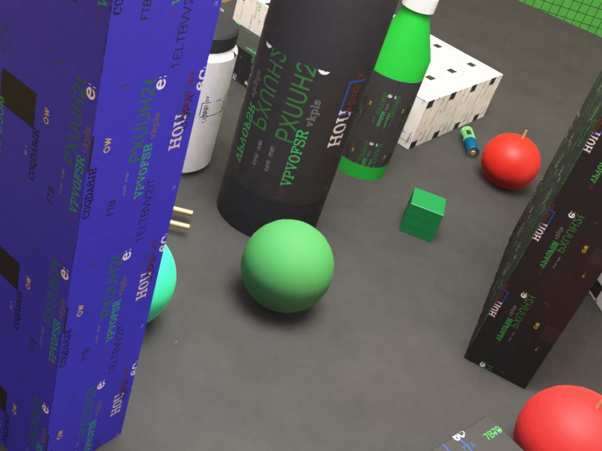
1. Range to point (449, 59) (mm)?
916 mm
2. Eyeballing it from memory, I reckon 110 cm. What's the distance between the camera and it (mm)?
916 mm
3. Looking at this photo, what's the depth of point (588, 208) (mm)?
488 mm
